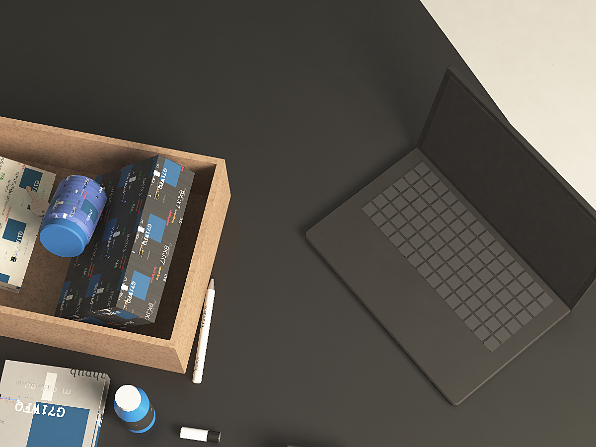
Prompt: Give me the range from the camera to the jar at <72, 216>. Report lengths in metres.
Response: 1.57 m

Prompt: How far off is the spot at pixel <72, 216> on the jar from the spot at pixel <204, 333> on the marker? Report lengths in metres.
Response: 0.24 m

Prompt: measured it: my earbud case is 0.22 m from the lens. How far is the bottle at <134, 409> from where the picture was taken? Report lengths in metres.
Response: 1.53 m

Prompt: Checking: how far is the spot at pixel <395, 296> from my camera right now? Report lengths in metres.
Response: 1.66 m

